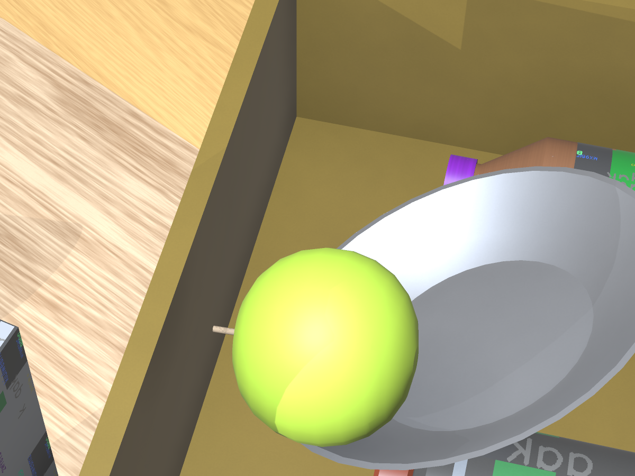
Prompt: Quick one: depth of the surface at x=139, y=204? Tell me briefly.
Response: The surface at x=139, y=204 sits 76.5 cm from the camera.

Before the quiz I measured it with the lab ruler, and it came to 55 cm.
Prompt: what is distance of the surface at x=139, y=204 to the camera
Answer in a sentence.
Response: Measured from the camera, the surface at x=139, y=204 is 55 cm away.

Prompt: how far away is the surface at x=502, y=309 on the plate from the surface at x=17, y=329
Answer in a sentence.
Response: Measured in 3D, the distance from the surface at x=502, y=309 on the plate to the surface at x=17, y=329 is 16 cm.

